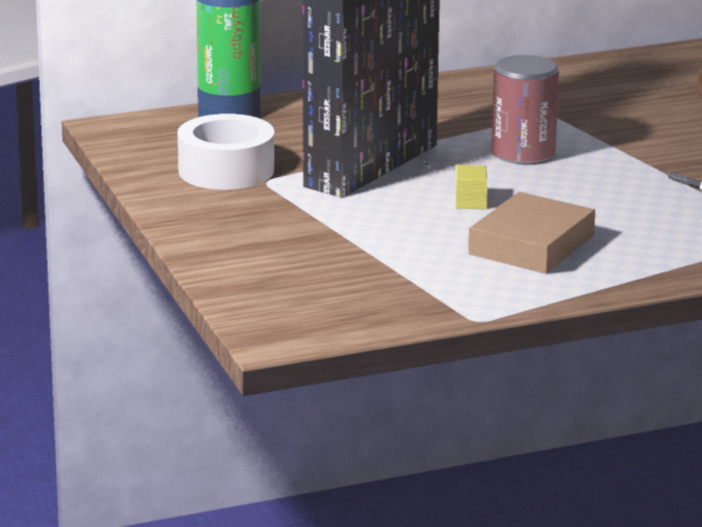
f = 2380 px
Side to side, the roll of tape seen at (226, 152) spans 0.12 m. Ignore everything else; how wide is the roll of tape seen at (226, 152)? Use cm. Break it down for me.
Actual size ≈ 12.0 cm (from the question)
So the width is 12.0 cm.
